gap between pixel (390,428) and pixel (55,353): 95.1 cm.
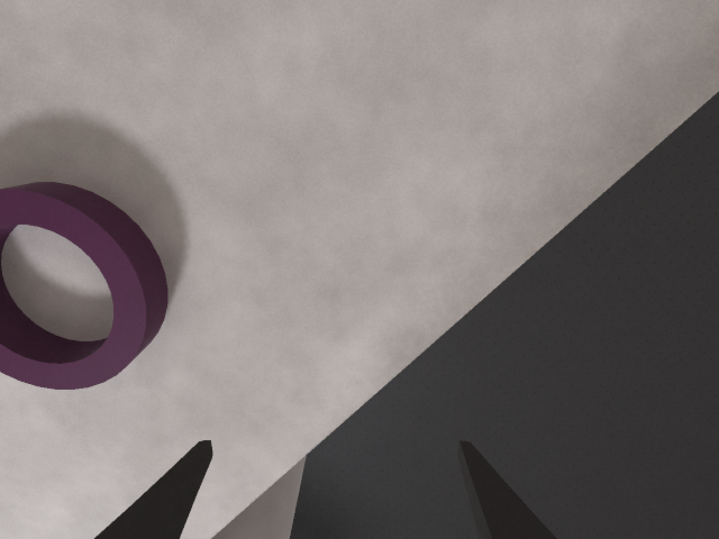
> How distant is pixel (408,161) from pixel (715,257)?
100.7 cm.
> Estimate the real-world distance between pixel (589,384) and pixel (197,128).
107.4 cm.
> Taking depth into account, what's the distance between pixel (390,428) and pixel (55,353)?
95.1 cm.
